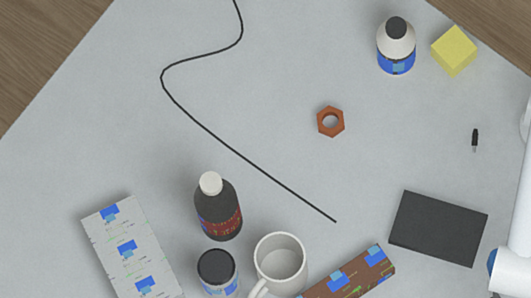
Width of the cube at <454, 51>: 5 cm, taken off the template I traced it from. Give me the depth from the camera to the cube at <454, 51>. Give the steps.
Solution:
Physical size = 5.0 cm (your figure)
Edge pixels: (439, 64), (468, 39)
Size in pixels = √((468 - 439)² + (64 - 39)²) = 38 px
Focal length ≈ 2660 px
Distance from the camera = focal length × physical size / size in pixels = 2660 × 5.0 / 38 = 350.0 cm
